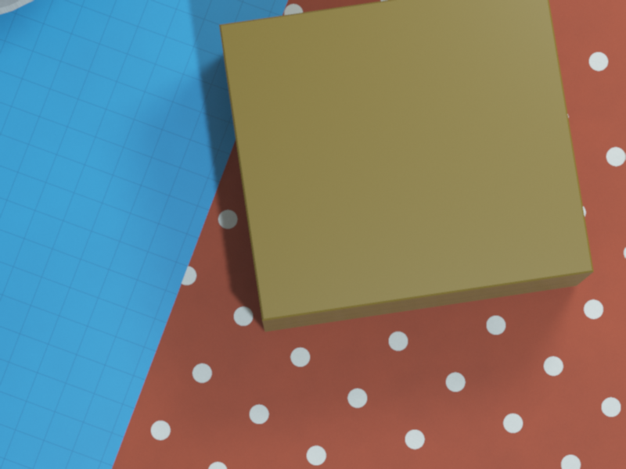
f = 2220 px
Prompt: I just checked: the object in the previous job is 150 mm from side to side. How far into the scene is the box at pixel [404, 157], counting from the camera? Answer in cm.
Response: 104.5

